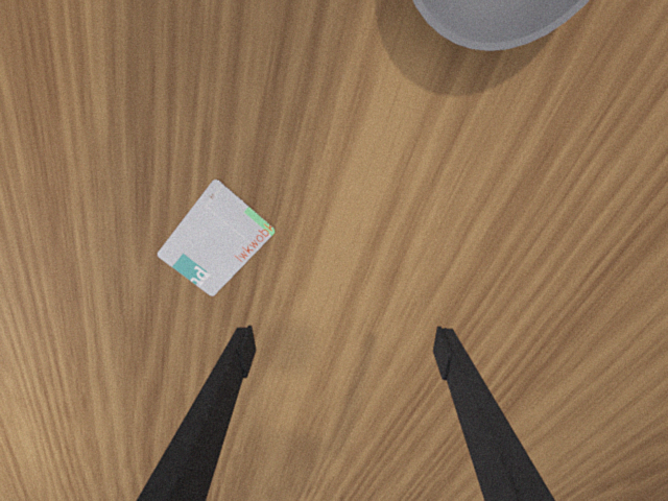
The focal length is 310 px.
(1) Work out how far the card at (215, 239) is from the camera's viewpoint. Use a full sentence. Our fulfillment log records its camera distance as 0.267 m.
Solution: In camera coordinates, the card at (215, 239) has a depth of 0.267 m.
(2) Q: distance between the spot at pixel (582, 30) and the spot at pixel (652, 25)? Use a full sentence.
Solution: The direct distance between the spot at pixel (582, 30) and the spot at pixel (652, 25) works out to 0.036 m.
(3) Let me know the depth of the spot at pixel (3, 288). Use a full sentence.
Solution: The distance between the lens and the spot at pixel (3, 288) is 0.32 m.
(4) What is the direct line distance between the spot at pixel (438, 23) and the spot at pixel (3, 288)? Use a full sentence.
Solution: The segment joining the spot at pixel (438, 23) and the spot at pixel (3, 288) has a length of 0.449 m.
